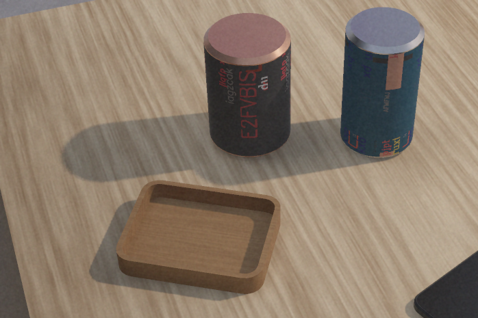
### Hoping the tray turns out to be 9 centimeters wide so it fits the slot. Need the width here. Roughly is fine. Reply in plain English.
12 centimeters or so.

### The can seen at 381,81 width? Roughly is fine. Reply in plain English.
Just about 6 centimeters.

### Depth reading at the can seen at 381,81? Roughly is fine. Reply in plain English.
Close to 81 centimeters.

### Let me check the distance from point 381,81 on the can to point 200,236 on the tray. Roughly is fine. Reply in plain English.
20 centimeters

